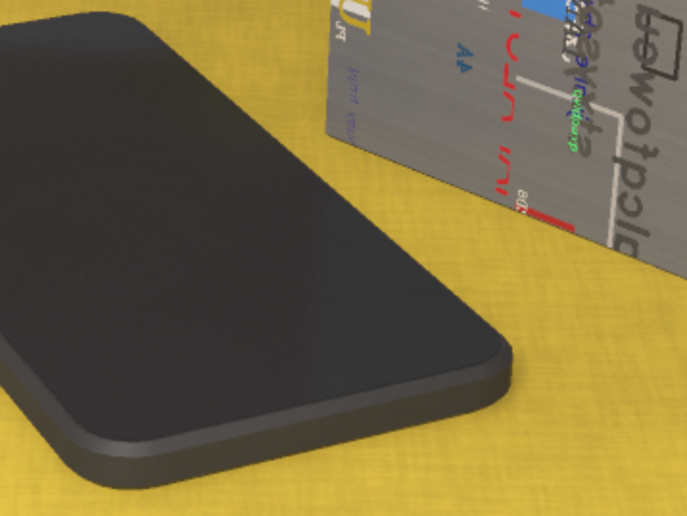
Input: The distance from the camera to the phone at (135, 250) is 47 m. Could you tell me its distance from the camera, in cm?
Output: Roughly 47 centimetres. The 47 m figure must have the wrong number or unit.
